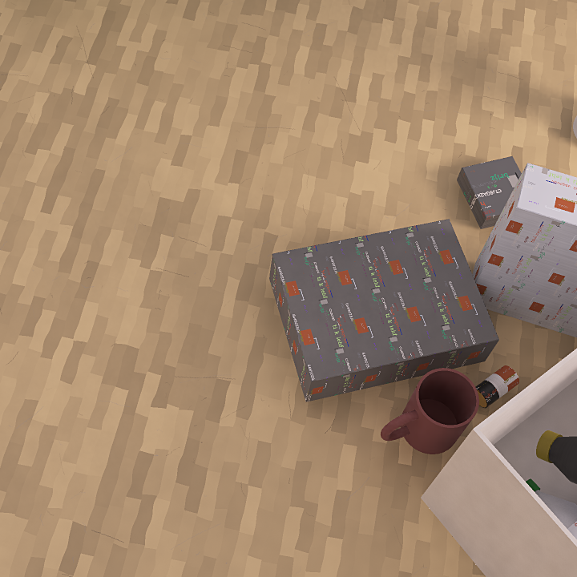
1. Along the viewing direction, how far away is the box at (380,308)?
approx. 1015 mm
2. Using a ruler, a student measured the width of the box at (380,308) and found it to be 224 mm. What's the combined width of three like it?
672 mm
